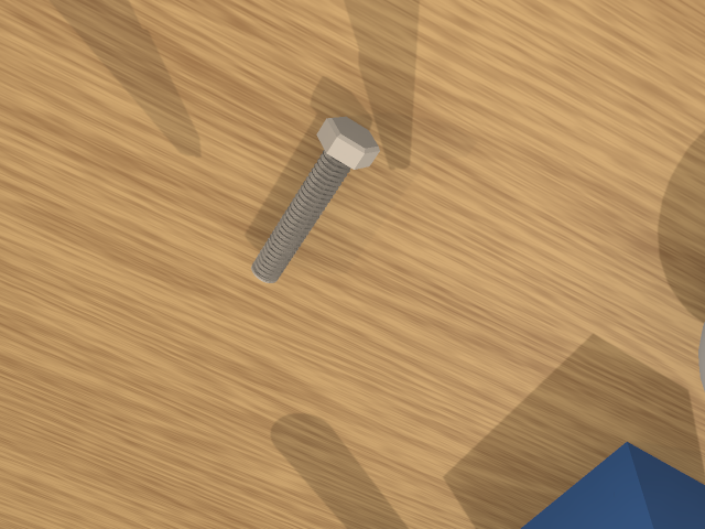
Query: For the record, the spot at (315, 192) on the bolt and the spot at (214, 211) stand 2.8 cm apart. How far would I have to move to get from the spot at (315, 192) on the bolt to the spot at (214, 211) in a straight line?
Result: 2.8 cm
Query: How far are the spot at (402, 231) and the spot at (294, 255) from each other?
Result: 2.6 cm
